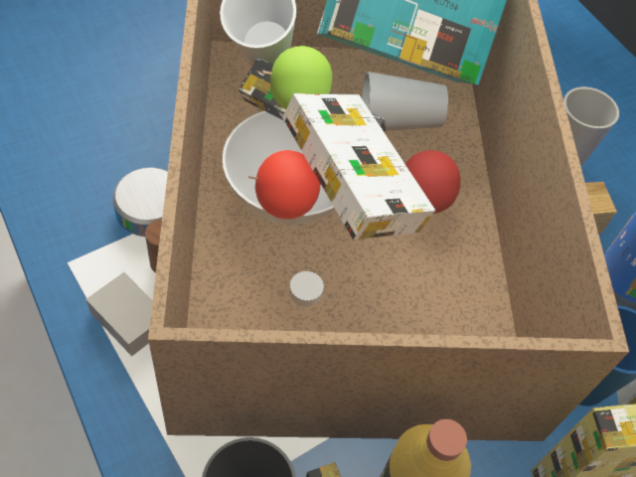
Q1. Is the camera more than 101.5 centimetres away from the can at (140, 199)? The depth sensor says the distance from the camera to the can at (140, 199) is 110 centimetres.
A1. yep

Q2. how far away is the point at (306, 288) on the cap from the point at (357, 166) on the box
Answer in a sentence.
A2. A string stretched from the point at (357, 166) on the box to the point at (306, 288) on the cap would measure 20 centimetres.

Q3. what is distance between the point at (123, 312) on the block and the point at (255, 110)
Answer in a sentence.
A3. The direct distance between the point at (123, 312) on the block and the point at (255, 110) works out to 42.5 centimetres.

